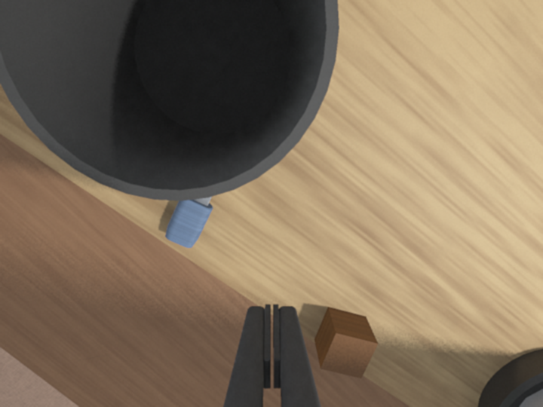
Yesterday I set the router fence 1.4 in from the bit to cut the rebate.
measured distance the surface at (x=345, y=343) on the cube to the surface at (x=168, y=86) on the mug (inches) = 6.7
